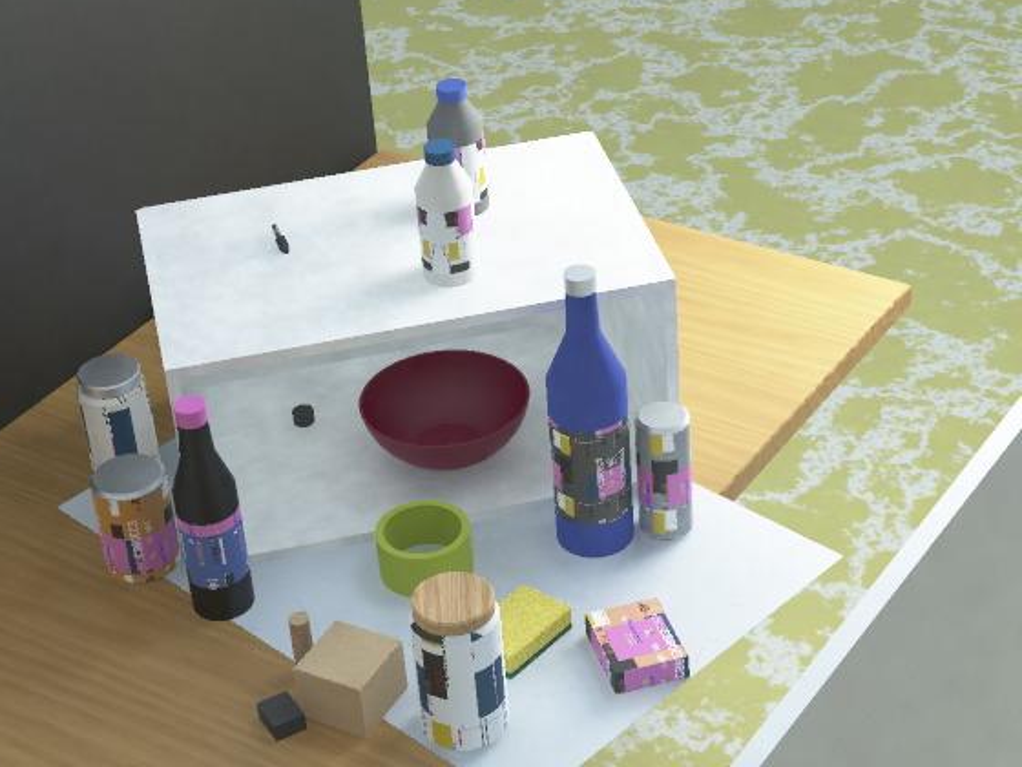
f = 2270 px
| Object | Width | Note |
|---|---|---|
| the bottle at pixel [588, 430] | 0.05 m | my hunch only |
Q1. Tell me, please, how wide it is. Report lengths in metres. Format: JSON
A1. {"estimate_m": 0.07}

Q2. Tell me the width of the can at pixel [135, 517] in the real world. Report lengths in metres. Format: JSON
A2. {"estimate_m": 0.07}

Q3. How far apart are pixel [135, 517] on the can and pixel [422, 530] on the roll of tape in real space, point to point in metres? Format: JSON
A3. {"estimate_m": 0.28}

